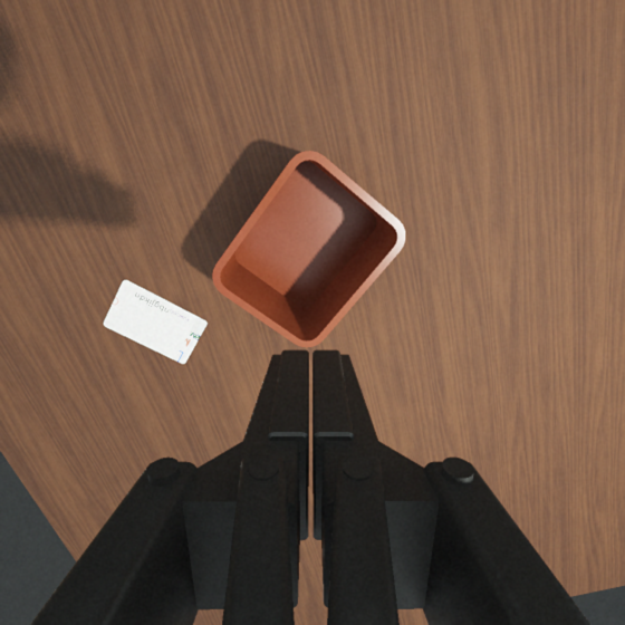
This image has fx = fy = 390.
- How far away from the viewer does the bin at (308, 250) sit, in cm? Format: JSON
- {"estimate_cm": 35.8}
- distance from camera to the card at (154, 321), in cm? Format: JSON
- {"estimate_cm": 37.9}
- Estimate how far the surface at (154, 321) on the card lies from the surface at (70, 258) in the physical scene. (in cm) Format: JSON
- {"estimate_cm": 9.2}
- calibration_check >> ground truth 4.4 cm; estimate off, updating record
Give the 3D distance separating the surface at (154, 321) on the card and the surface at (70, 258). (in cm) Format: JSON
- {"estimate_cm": 4.4}
